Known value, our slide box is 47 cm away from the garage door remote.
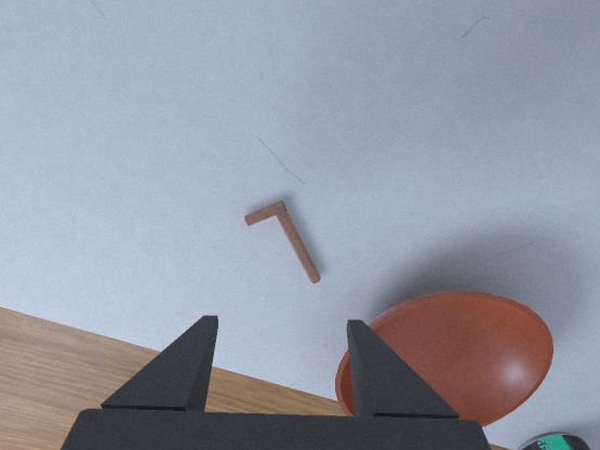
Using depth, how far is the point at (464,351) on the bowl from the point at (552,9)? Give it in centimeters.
roughly 18 cm

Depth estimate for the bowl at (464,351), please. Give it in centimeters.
roughly 23 cm

